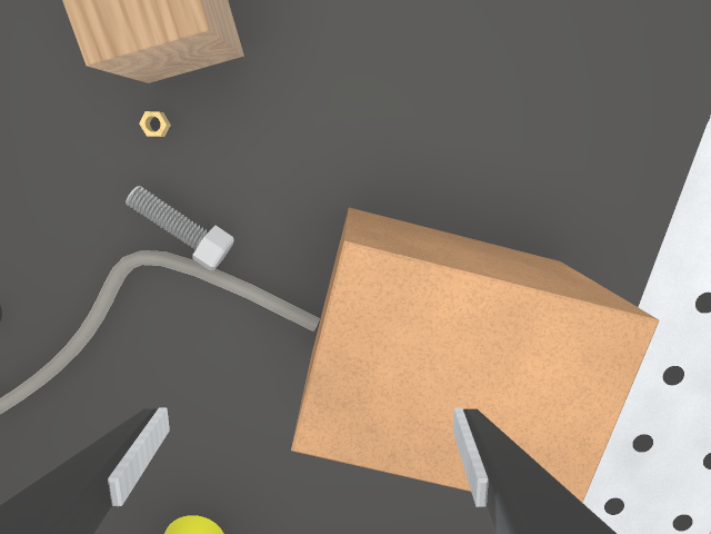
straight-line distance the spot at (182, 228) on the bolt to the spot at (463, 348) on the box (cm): 12.5
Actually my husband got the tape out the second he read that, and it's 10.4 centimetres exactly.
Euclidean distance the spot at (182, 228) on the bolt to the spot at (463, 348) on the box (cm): 10.4
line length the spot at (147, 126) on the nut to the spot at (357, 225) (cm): 8.3
